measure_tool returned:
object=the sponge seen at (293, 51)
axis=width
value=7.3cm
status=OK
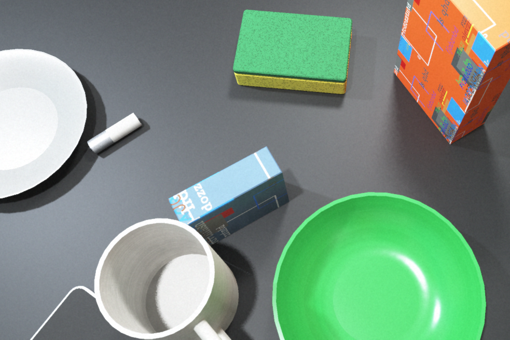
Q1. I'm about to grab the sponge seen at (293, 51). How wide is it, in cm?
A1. 7.3cm.

